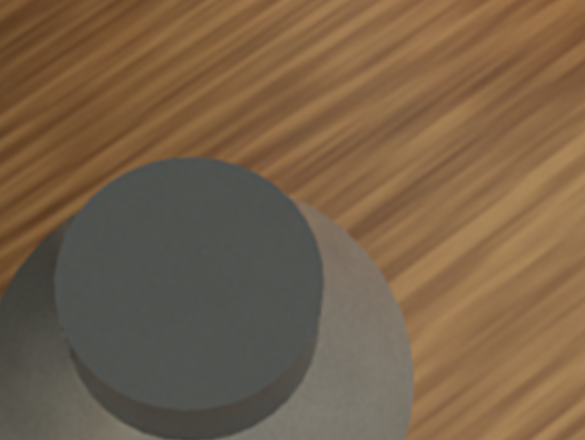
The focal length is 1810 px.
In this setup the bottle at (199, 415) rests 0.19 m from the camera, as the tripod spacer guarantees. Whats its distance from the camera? 0.19 m.
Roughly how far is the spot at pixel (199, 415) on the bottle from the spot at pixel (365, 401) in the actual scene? Around 0.031 m.
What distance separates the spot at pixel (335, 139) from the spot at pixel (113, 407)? Around 0.133 m.
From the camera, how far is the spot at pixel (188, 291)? Around 0.193 m.
